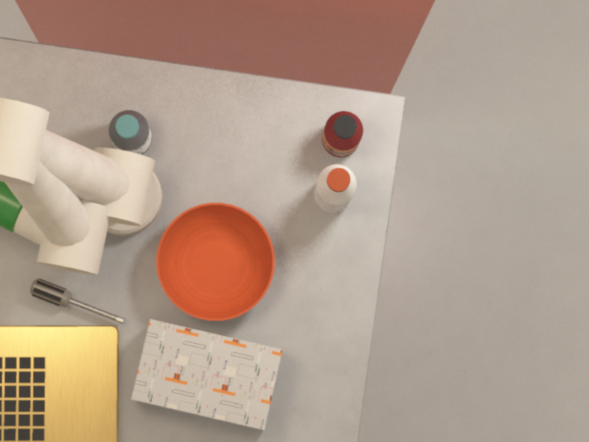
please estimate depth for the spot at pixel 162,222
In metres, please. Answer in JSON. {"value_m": 2.39}
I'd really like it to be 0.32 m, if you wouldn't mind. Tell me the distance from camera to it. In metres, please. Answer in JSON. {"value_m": 2.39}
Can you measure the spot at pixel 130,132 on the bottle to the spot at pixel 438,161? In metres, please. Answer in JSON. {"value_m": 1.16}
